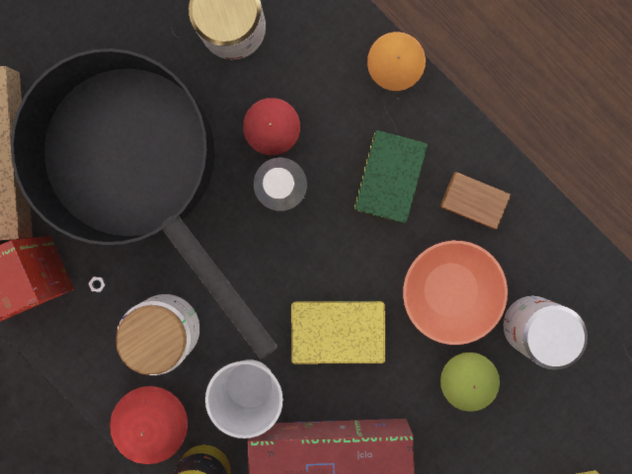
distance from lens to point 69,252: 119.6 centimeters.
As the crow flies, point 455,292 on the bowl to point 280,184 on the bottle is 28.1 centimeters.
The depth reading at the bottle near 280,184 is 102.3 centimeters.
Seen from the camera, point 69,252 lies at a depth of 119.6 centimeters.
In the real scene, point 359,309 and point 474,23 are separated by 110.4 centimeters, point to point.
